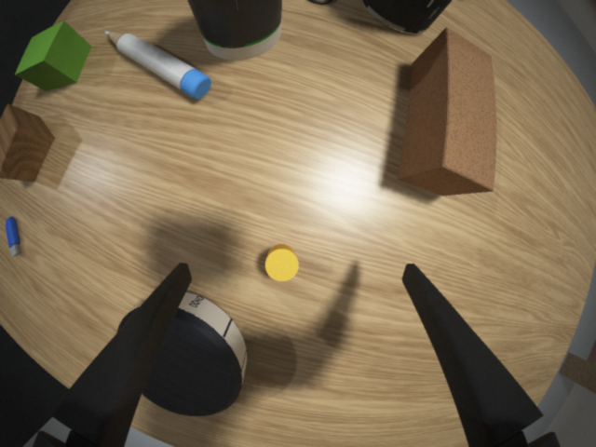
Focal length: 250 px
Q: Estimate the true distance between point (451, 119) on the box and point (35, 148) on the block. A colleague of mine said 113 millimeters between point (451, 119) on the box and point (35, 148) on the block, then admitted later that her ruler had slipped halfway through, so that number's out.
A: ~298 millimeters
